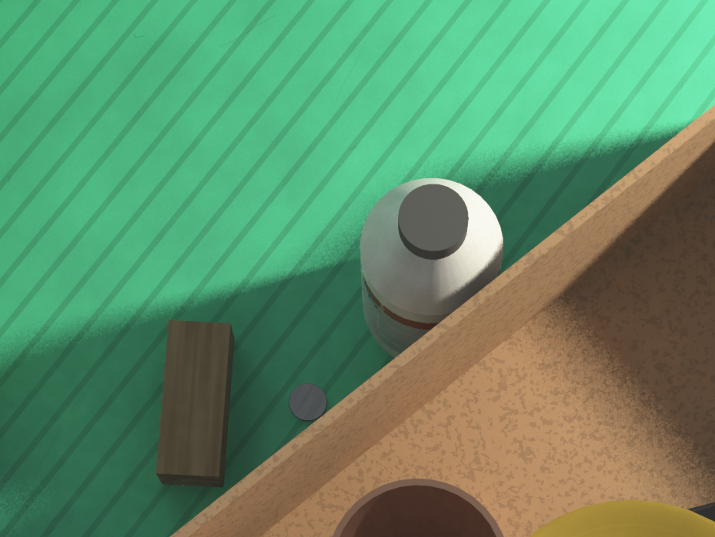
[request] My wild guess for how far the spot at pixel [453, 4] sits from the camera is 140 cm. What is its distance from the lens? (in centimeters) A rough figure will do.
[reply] 110
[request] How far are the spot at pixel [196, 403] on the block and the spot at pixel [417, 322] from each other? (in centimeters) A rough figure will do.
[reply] 12
